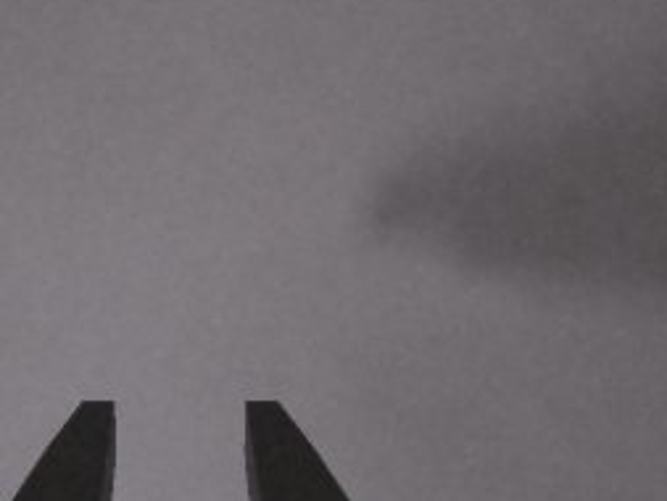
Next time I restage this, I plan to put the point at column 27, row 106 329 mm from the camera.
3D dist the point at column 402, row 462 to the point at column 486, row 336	33 mm.
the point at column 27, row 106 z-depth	290 mm.
